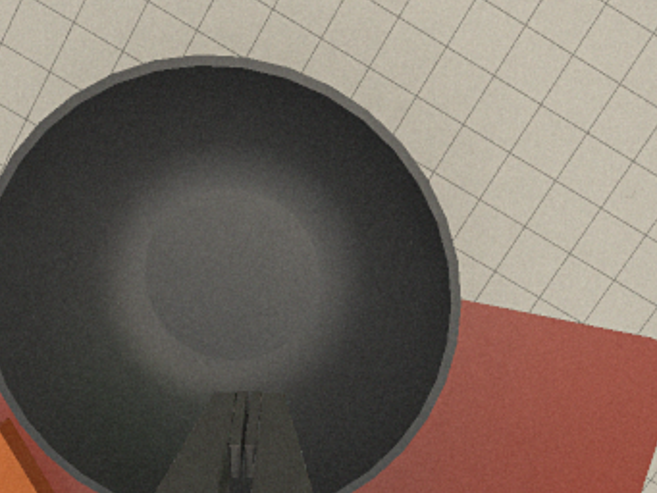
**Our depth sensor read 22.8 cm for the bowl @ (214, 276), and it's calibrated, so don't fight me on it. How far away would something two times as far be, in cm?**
45.6 cm

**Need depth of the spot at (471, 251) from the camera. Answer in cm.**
23 cm

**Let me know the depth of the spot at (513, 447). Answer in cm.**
24.2 cm

